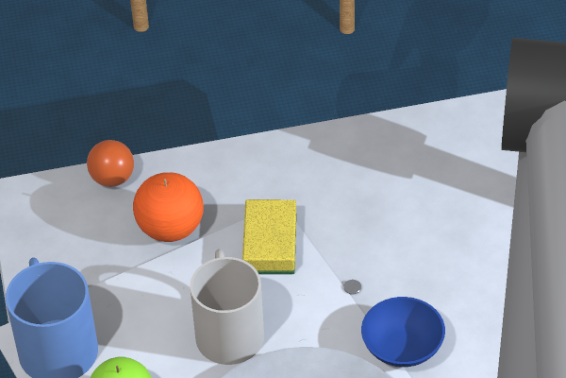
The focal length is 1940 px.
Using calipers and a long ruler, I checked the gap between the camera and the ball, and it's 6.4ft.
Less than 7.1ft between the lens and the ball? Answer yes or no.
yes

